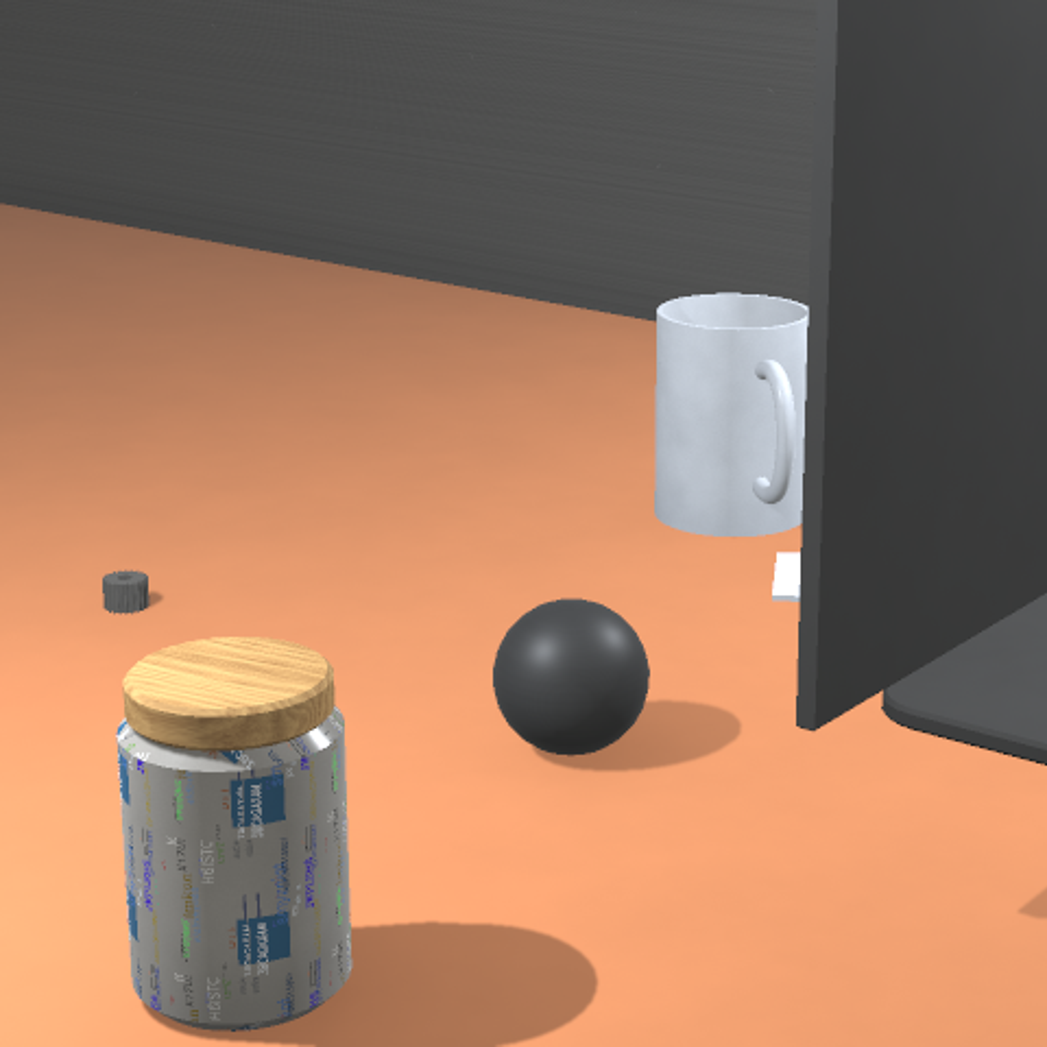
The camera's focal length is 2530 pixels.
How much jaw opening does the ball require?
roughly 65mm
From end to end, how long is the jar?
Maybe 132mm.
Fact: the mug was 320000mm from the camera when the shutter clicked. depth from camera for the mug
320000mm can't be right. It looks like about 1343mm.
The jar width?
I'd say 73mm.
